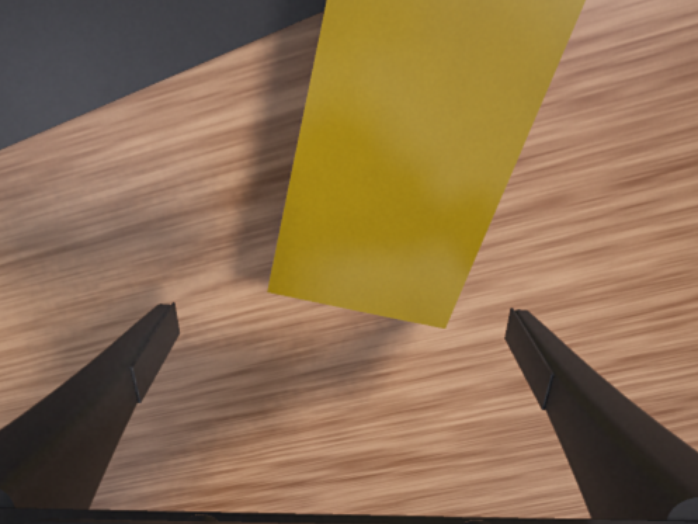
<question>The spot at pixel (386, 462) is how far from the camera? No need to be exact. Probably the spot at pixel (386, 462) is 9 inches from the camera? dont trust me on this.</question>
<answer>Somewhere near 8 inches.</answer>
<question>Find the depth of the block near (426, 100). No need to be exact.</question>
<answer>I'd estimate 4 inches.</answer>
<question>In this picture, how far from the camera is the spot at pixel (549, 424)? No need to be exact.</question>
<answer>8 inches from the camera.</answer>
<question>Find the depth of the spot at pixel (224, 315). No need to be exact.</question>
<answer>About 7 inches from the camera.</answer>
